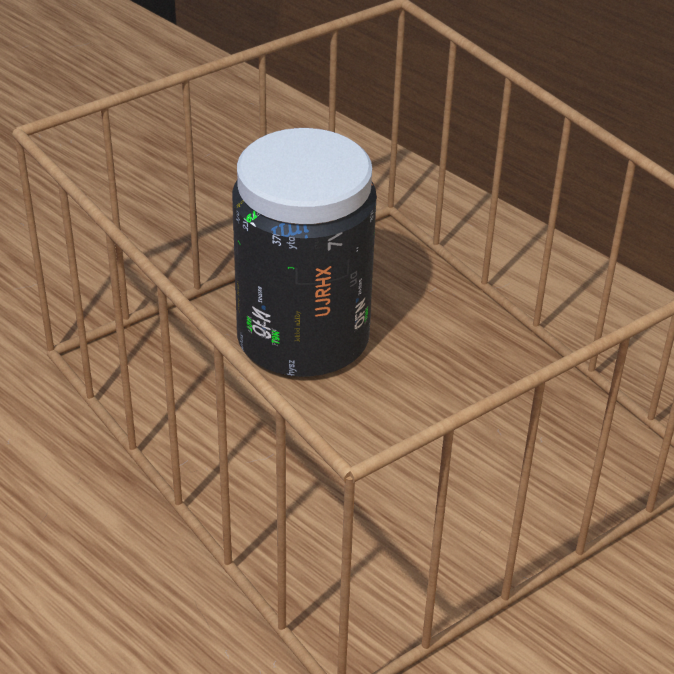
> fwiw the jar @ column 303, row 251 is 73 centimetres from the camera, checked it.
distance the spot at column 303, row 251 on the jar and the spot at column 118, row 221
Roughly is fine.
I get 12 centimetres.
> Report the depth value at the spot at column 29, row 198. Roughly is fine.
Depth: 73 centimetres.
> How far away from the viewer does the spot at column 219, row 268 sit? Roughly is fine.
87 centimetres.
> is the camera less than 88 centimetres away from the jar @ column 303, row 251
Yes.
